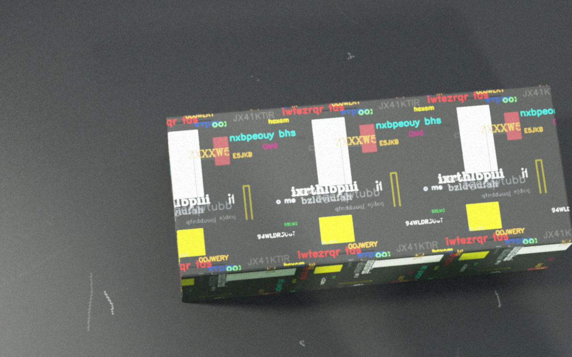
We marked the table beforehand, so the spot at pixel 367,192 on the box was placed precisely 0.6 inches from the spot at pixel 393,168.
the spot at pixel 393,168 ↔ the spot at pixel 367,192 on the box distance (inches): 0.6
